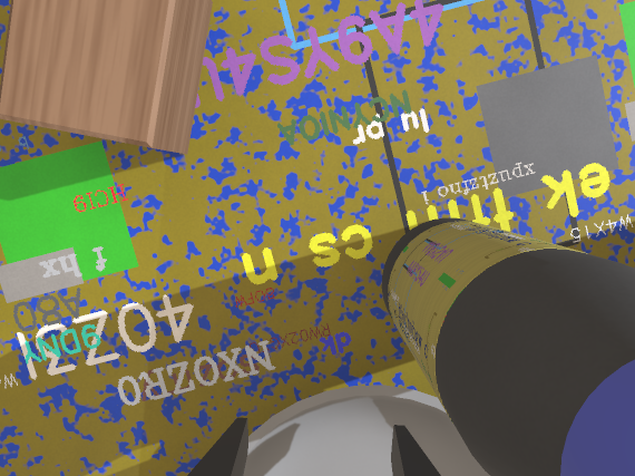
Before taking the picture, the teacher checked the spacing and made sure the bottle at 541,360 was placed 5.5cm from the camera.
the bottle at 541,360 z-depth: 5.5cm
